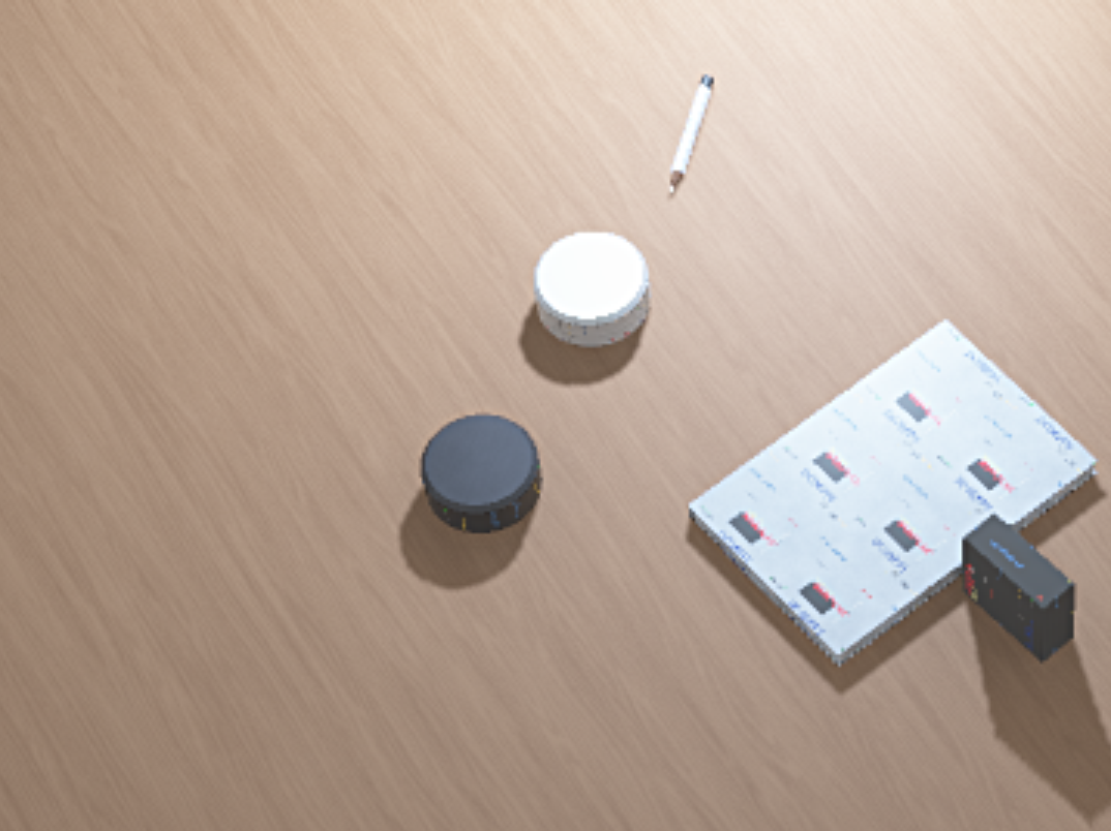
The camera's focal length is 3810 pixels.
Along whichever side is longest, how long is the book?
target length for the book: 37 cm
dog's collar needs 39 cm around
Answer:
25 cm.
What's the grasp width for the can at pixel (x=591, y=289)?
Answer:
8 cm.
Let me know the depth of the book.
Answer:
272 cm.
